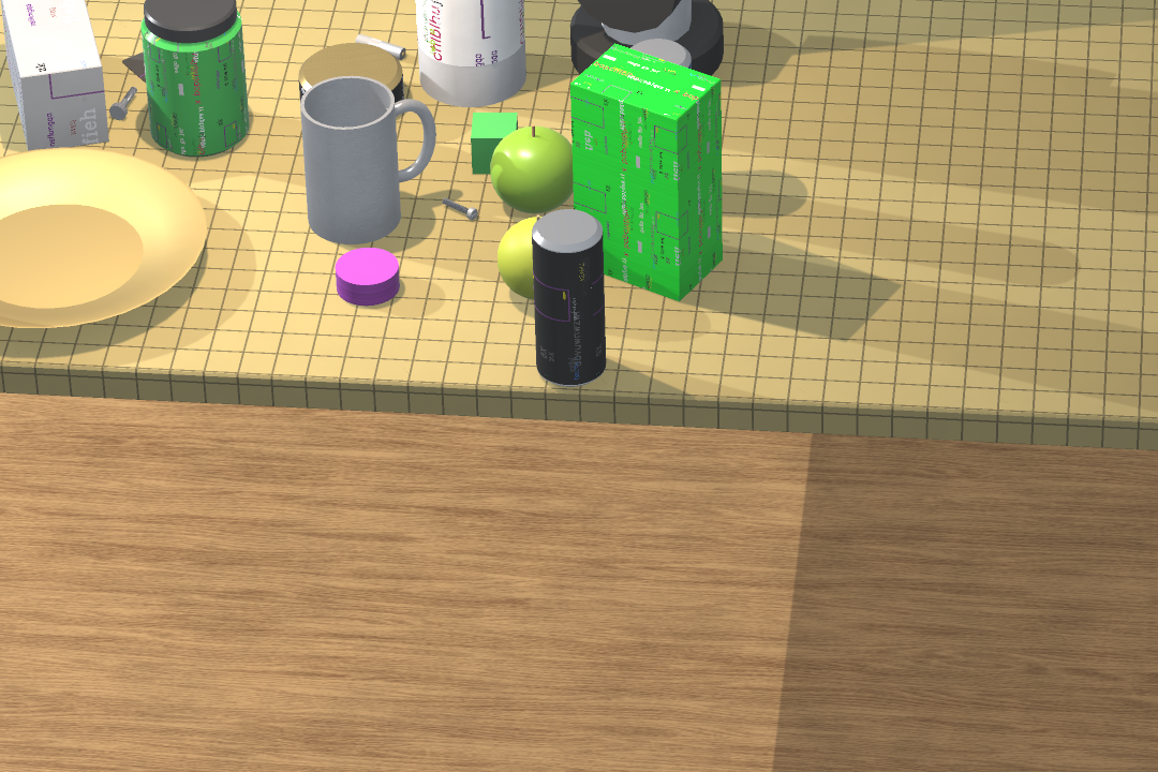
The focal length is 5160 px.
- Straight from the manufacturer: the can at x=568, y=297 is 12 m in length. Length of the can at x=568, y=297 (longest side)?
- It looks closer to 0.14 m, so I'd double-check that 12 m.
